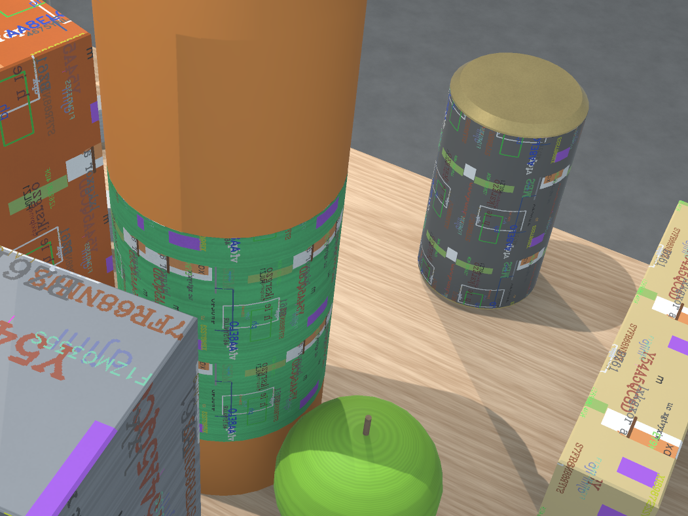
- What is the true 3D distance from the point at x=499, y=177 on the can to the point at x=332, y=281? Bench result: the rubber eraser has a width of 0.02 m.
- 0.12 m
